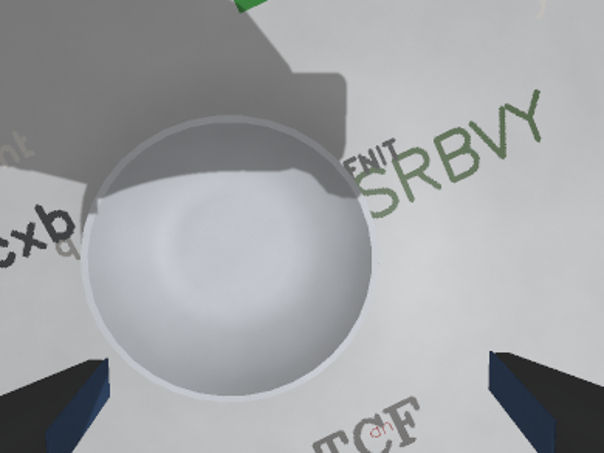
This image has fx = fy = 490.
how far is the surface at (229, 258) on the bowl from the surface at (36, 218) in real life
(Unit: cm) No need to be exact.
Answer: ~10 cm.
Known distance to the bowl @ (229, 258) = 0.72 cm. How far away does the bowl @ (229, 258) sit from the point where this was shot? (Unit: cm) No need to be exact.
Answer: Roughly 25 cm. The 0.72 cm figure must have the wrong number or unit.
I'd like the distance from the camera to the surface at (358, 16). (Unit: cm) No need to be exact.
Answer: ~23 cm.
